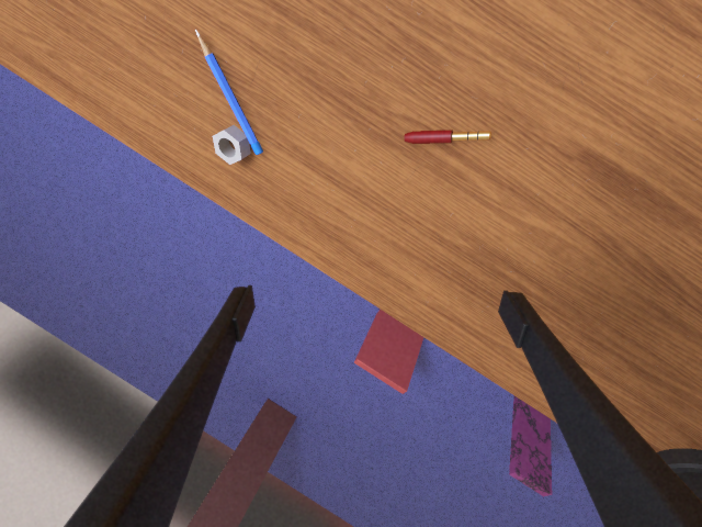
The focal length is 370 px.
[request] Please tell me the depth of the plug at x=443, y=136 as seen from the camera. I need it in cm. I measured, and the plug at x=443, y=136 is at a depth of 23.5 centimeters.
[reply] 23.5 centimeters
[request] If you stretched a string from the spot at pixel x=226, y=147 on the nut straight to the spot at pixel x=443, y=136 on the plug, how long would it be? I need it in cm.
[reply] 18.1 centimeters
